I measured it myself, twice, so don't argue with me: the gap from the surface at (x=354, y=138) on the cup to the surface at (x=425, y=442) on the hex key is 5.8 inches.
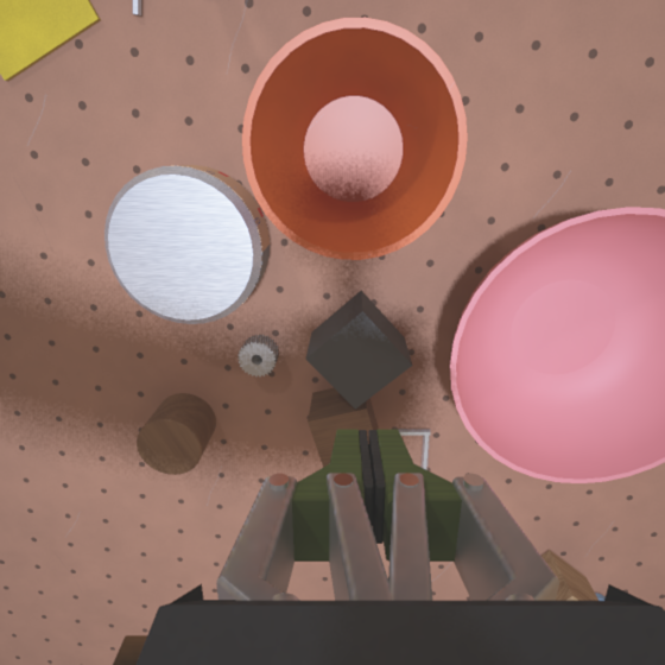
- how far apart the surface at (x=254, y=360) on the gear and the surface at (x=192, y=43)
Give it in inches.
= 5.2
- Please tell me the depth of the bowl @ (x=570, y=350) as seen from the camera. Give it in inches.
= 8.4
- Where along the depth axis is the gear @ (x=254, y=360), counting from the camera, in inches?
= 8.5
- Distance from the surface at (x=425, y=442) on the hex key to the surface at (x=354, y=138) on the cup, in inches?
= 5.8
